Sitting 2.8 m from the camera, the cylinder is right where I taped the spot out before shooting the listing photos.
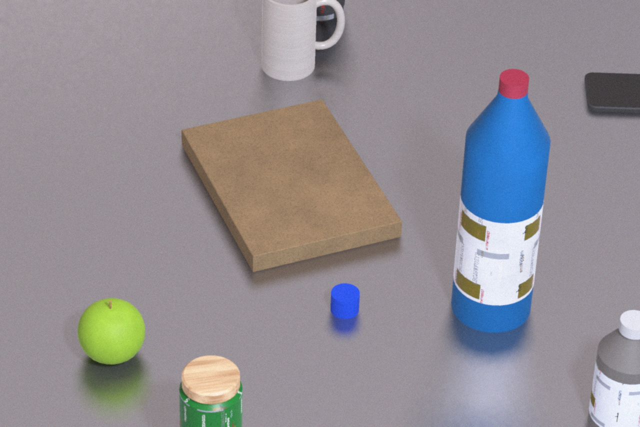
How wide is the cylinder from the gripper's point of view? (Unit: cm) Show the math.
Distance ≈ 280.0 cm (from the question)
Edge pixels: (330, 300), (359, 301)
Size in the image = √((359 − 330)² + (301 − 300)²) = 29 px
Focal length ≈ 2210 px
True size = distance × size in the image ÷ focal length = 280.0 × 29 ÷ 2210 = 3.7 cm
